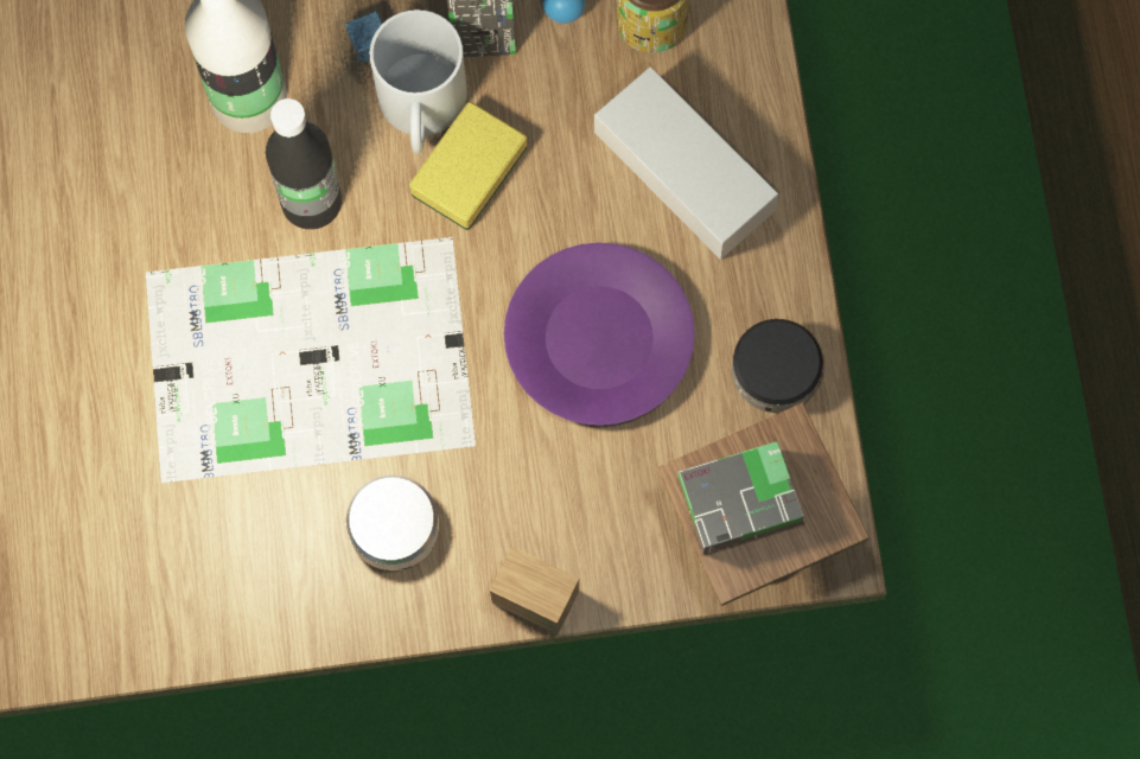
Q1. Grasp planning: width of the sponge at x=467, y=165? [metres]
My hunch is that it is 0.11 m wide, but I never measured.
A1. It's about 0.07 m across.

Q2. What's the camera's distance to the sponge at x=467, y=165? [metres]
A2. Estimated at 2.88 m.

